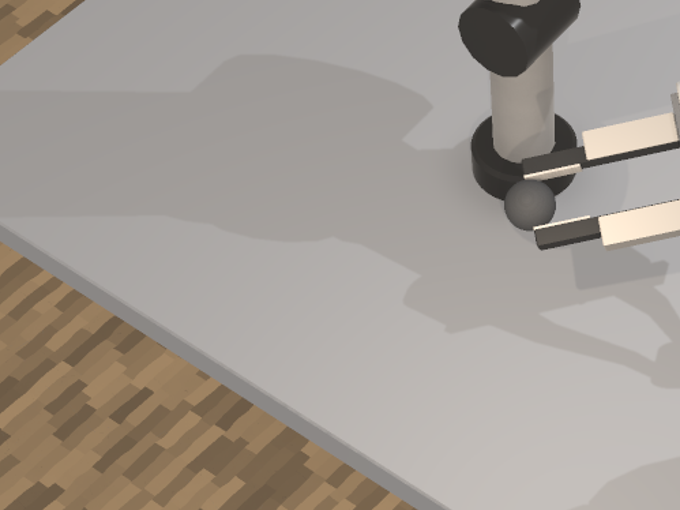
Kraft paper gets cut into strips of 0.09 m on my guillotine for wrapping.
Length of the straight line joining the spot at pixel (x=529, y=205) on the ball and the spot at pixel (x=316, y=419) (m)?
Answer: Estimated: 0.32 m.
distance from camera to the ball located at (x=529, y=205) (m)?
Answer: Approximately 2.01 m.
